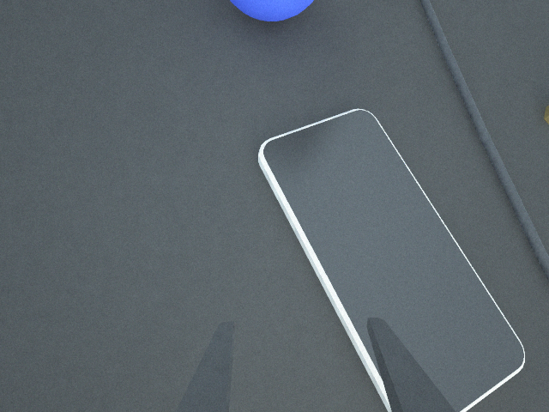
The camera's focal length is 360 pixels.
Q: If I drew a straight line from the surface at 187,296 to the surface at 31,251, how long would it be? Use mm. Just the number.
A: 71
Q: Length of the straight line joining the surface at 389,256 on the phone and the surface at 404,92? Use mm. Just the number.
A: 112
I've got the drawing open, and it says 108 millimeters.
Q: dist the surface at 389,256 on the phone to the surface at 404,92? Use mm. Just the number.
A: 108
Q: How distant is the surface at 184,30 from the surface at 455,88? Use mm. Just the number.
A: 169
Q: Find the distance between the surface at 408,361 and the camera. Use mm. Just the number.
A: 92
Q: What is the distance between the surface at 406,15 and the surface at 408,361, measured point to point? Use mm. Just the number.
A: 235
